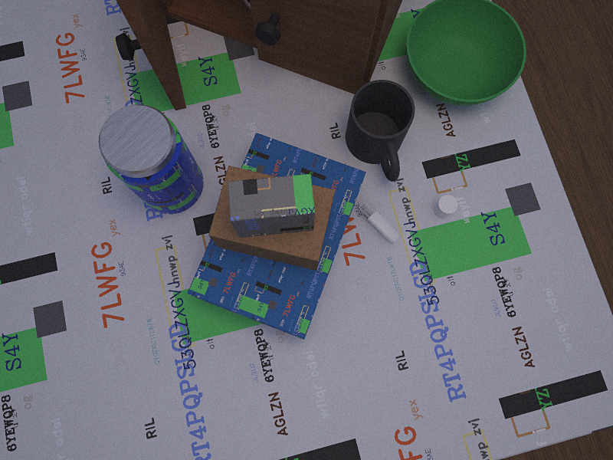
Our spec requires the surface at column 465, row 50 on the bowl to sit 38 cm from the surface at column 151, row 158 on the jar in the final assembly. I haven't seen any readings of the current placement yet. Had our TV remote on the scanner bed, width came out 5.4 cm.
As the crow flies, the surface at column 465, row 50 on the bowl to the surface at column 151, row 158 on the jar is 42.2 cm.
